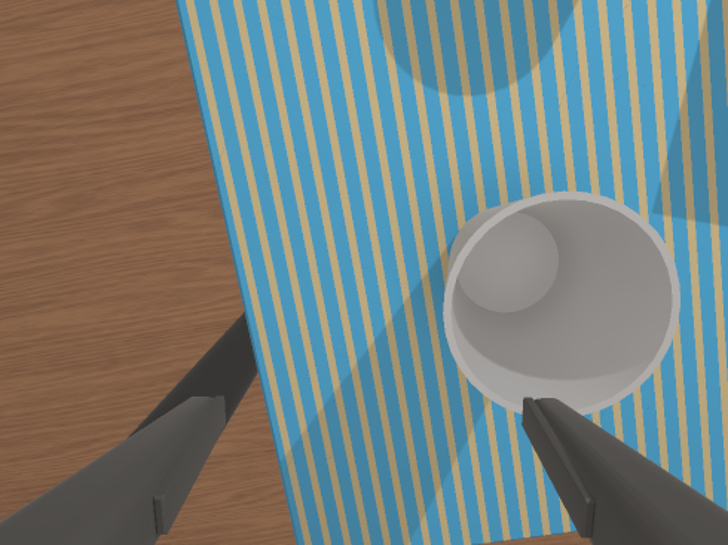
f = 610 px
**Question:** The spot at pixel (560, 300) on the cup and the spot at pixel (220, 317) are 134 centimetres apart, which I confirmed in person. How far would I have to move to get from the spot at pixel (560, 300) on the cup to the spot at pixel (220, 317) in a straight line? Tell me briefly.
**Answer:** Straight line: 134 centimetres.

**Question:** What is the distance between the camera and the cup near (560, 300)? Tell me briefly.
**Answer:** 39 centimetres from the camera.

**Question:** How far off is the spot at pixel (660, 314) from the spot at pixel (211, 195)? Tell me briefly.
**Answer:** 140 centimetres

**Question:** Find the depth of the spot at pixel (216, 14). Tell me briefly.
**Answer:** 39 centimetres.

